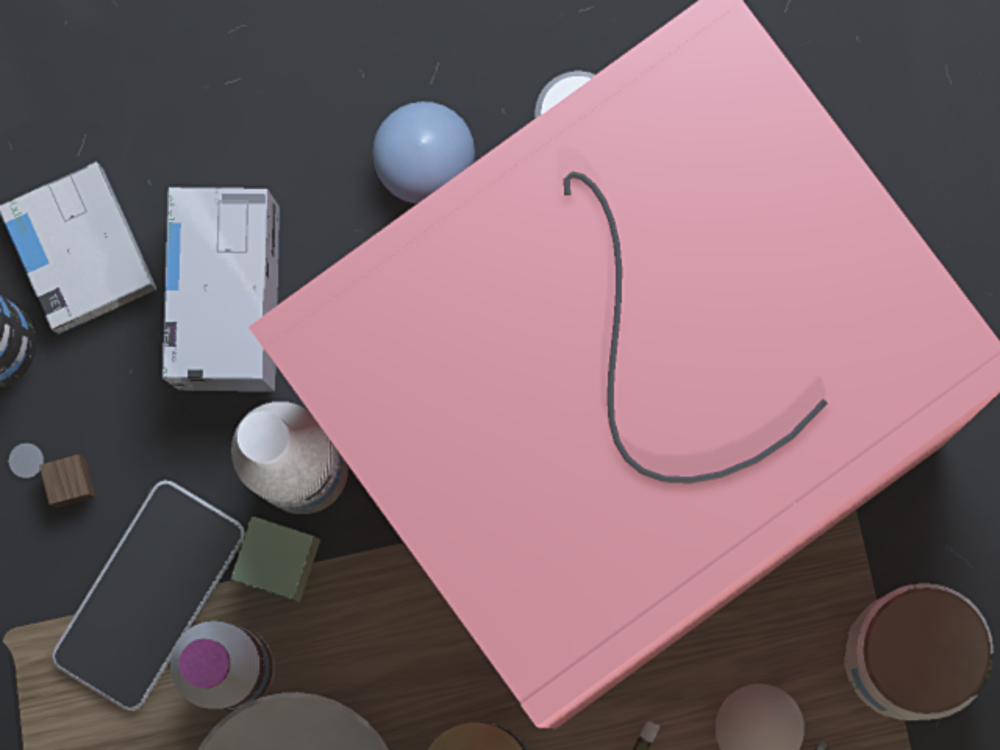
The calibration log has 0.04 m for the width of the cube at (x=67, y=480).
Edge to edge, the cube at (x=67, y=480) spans 0.04 m.
